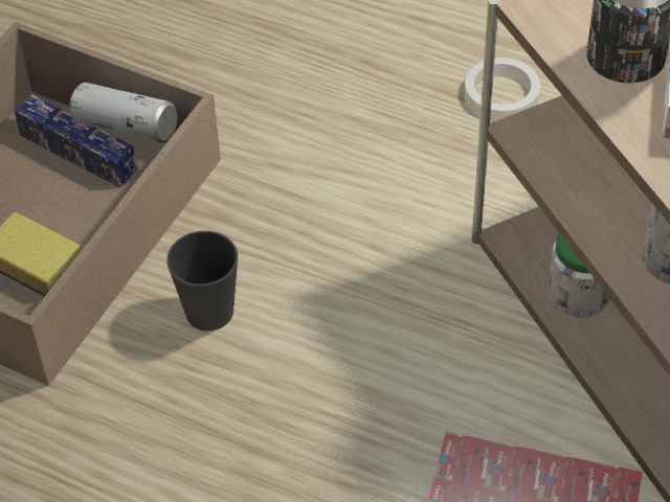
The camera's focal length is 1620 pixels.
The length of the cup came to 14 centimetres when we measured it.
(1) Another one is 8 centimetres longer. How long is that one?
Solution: 22 centimetres
